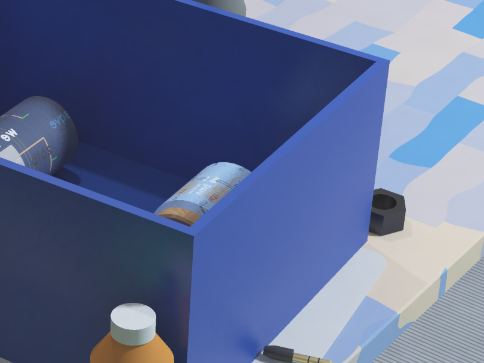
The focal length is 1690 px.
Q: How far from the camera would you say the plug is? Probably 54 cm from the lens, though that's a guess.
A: It's about 127 cm away.
